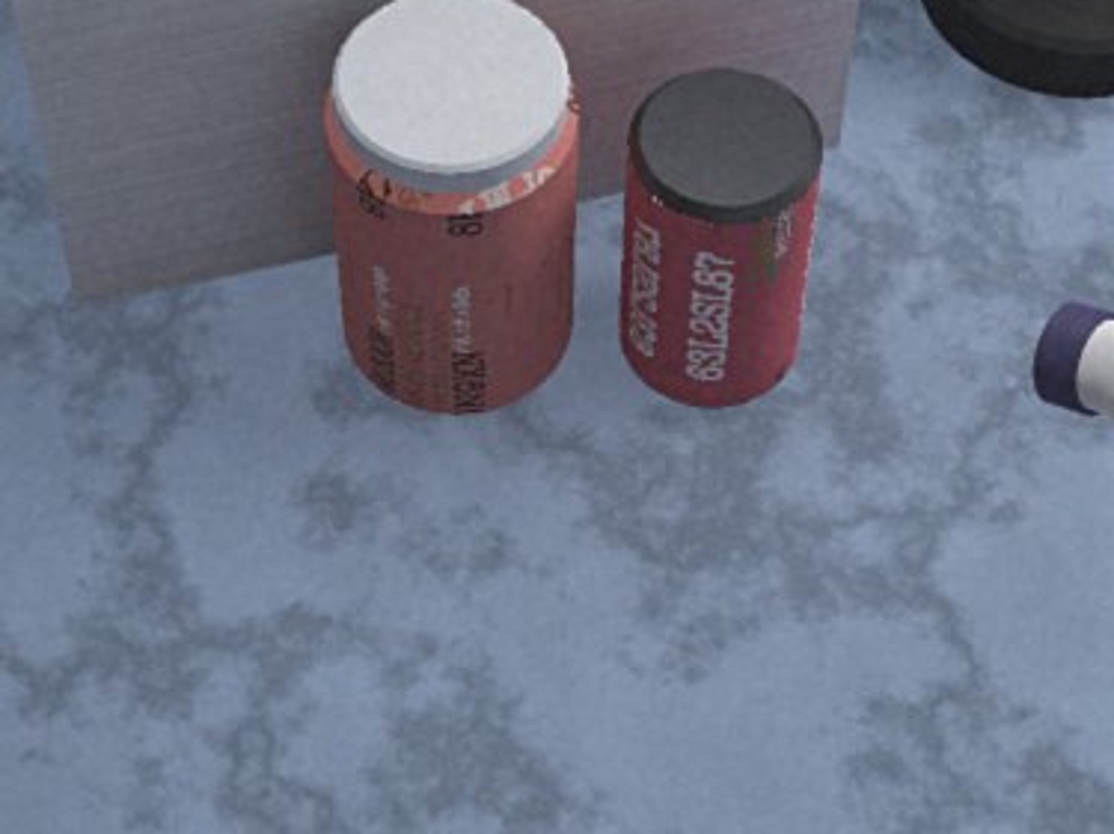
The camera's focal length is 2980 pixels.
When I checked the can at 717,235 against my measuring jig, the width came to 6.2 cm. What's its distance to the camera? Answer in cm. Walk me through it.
True span = 6.2 cm (given)
Edges: (624, 231), (808, 243)
Span in the image = sqrt((808 - 624)^2 + (243 - 231)^2) = 184 px
Depth = focal length * true span / span in the image = 2980 * 6.2 / 184 = 100.4 cm
